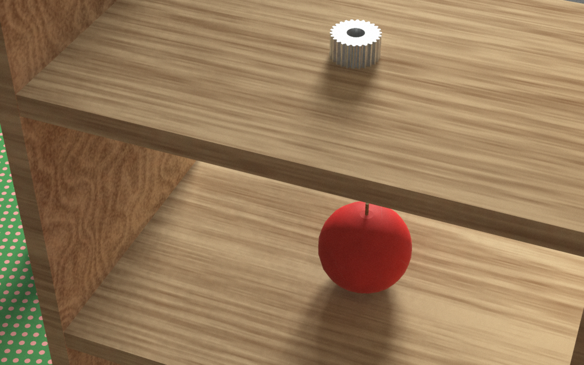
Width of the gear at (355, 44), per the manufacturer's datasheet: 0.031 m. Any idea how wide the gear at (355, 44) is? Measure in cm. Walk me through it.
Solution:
Real size = 3.1 cm, as given
No estimate is needed, so the answer is 3.1 cm.
